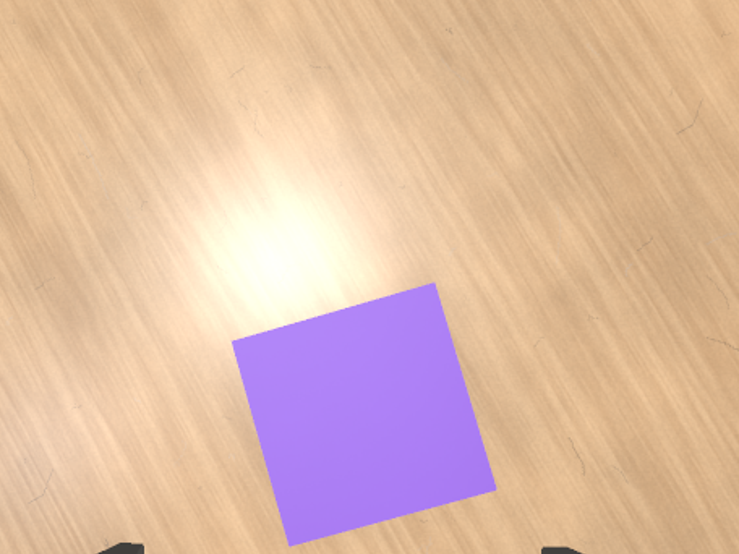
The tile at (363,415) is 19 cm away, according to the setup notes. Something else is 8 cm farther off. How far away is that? 27 cm
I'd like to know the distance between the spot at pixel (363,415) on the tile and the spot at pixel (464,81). 9.2 cm
